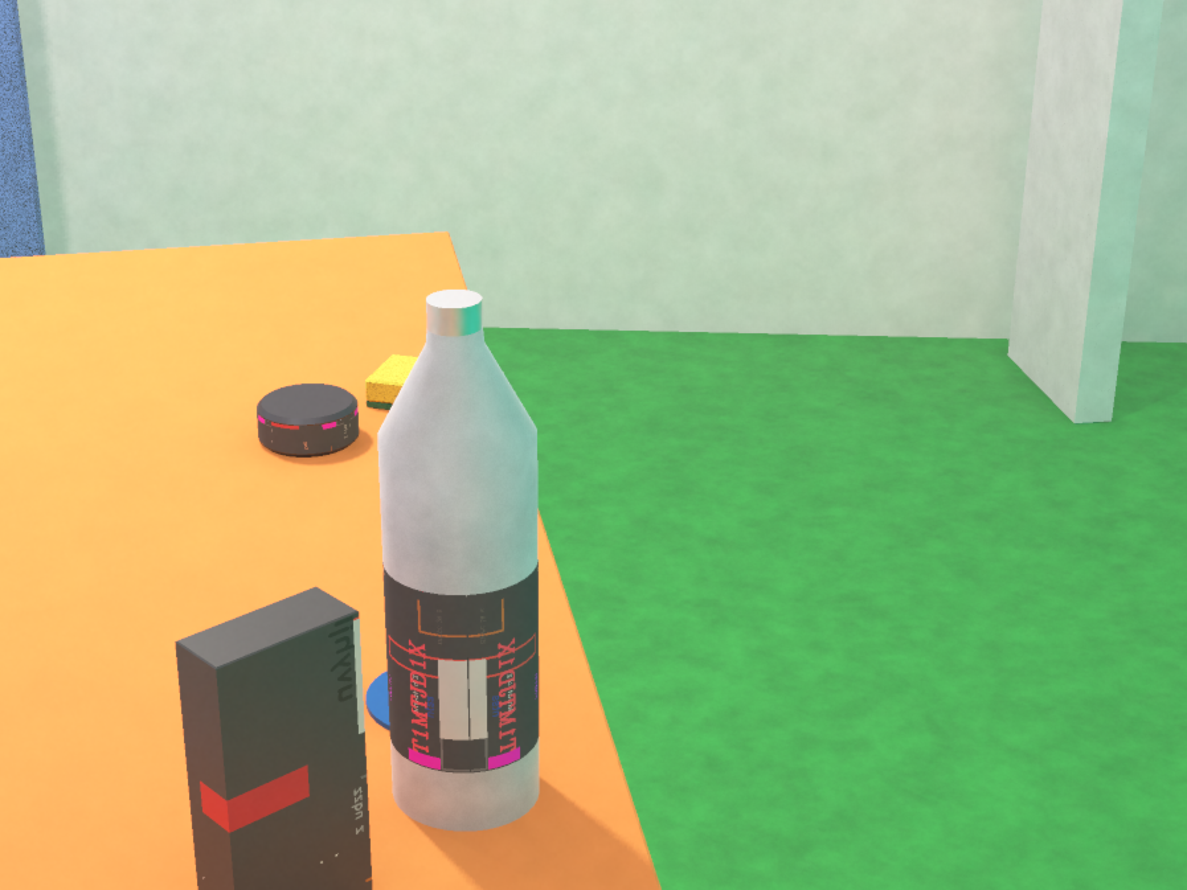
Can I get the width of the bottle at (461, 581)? ~8.6 centimeters
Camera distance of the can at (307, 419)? ~164 centimeters
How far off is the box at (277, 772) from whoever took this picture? ~102 centimeters
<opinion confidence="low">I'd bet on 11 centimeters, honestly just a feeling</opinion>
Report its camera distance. ~102 centimeters
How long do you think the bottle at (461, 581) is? ~31.7 centimeters
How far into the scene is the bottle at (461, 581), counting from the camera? ~109.3 centimeters
